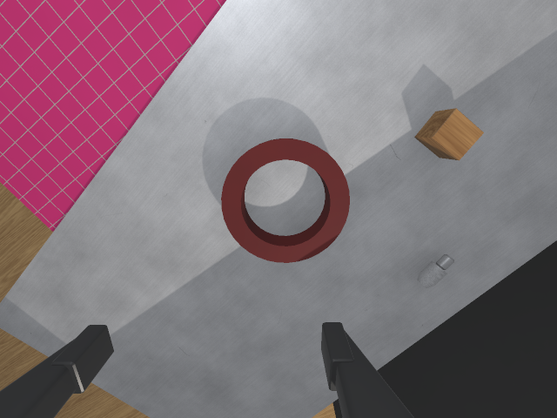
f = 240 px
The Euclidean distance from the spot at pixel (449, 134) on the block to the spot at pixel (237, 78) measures 17.4 centimeters.
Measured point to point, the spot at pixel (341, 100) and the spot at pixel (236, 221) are 13.6 centimeters apart.
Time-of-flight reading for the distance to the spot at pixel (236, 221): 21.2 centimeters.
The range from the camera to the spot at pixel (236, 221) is 21.2 centimeters.
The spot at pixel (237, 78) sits 20.2 centimeters from the camera.
